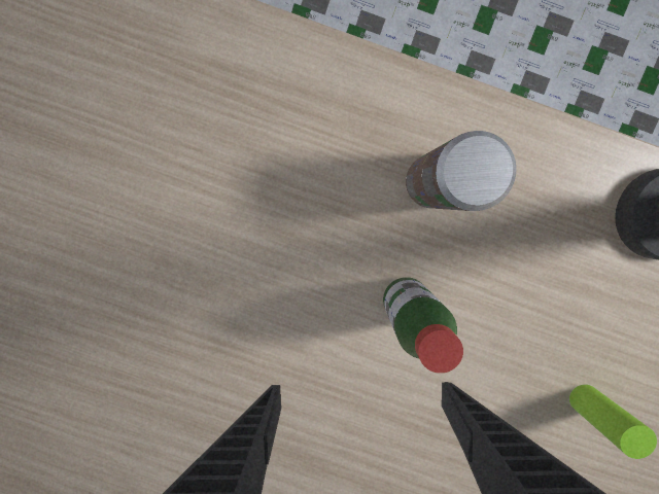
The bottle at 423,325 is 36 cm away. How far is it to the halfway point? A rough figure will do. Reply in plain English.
That would be 18 cm.

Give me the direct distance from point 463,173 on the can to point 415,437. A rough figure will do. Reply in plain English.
I get 38 cm.

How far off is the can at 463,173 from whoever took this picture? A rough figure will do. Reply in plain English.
33 cm from the camera.

